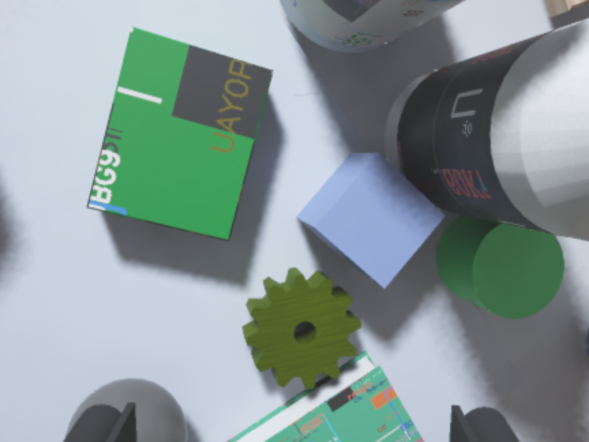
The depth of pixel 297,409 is 240 mm.
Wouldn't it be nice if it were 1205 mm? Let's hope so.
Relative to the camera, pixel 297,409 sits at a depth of 240 mm.
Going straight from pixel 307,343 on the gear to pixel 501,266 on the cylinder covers 81 mm.
